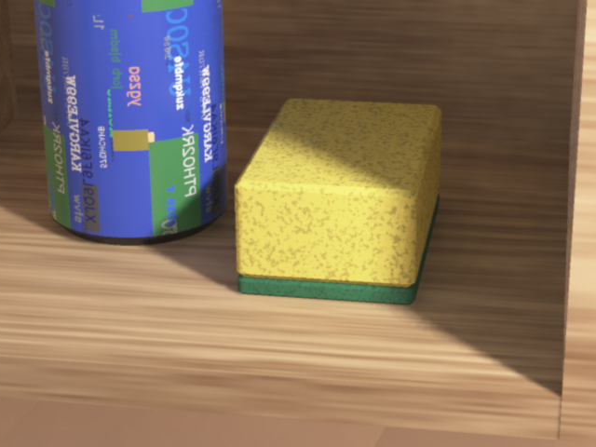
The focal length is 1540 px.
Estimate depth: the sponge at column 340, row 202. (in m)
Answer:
0.492 meters.
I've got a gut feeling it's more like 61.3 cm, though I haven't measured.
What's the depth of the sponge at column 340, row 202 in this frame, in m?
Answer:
0.492 meters.
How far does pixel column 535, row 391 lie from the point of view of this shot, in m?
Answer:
0.448 meters.
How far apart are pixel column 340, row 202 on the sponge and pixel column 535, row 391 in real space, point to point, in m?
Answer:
0.09 meters.
